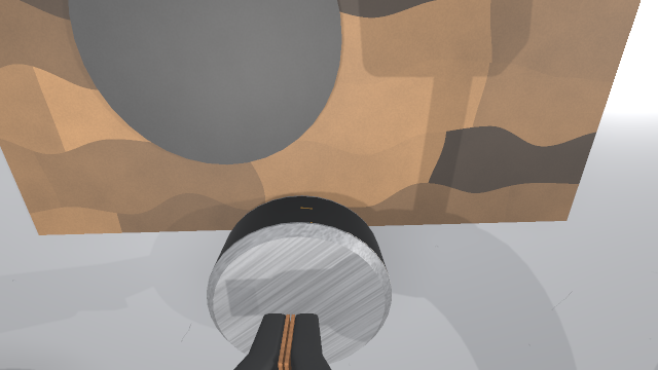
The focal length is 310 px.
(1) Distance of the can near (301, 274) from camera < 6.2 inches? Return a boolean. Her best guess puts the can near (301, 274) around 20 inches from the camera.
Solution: true
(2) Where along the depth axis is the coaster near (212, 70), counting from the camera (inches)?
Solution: Around 5 inches.
